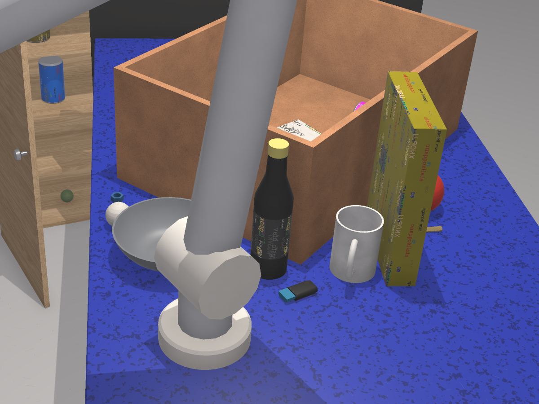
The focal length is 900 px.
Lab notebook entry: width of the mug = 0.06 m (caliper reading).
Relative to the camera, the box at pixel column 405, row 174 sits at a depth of 1.08 m.
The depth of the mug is 1.13 m.
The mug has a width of 0.06 m.
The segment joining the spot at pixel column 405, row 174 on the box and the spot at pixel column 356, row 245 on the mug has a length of 0.11 m.
